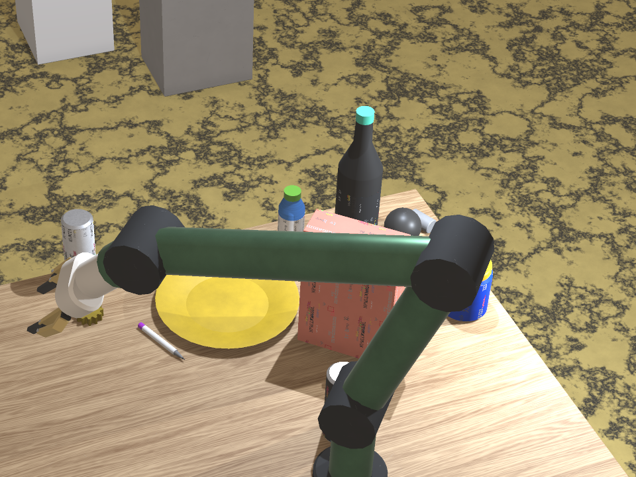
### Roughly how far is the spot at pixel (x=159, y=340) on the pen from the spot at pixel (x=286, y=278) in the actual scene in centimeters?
Just about 53 centimeters.

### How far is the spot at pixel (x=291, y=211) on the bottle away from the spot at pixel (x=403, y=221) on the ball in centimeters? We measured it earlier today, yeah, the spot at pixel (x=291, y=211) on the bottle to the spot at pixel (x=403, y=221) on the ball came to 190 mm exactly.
It comes to 19 centimeters.

